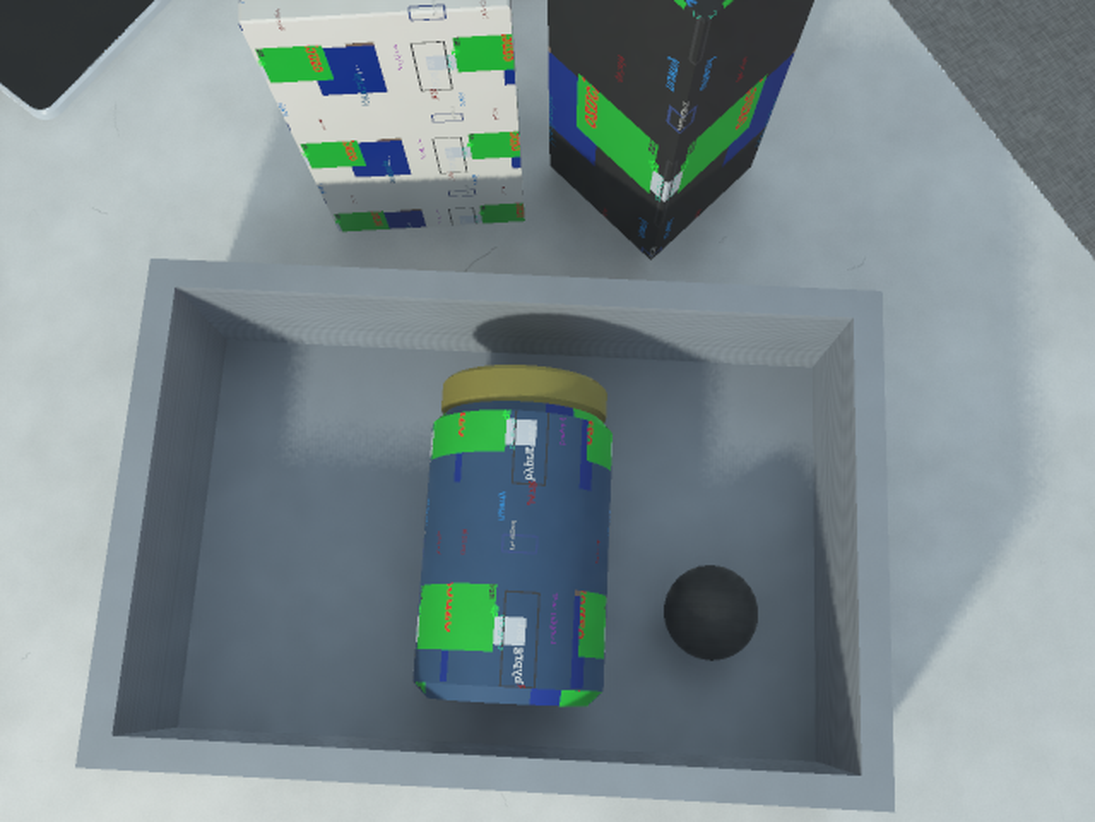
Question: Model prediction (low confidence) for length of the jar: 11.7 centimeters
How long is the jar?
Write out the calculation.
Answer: Distance from the camera ~ 41.6 cm
Opposite edges: (507, 702), (521, 365)
Size in the image = sqrt((521 - 507)**2 + (702 - 365)**2) = 337 px
Focal length ~ 1080 px
Physical size = distance from the camera * size in the image / focal length = 41.6 * 337 / 1080 = 13.0 cm
